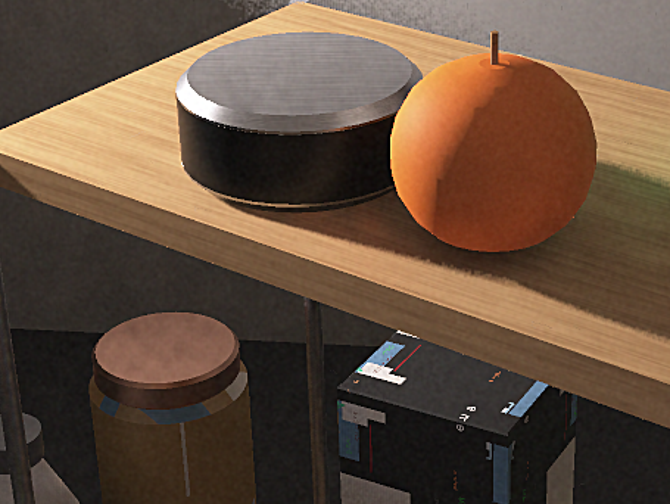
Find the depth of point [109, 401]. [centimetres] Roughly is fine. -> 82 centimetres
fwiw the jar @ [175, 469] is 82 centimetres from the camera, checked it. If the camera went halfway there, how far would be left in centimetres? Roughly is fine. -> 41 centimetres
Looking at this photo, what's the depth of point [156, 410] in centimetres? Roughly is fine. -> 81 centimetres
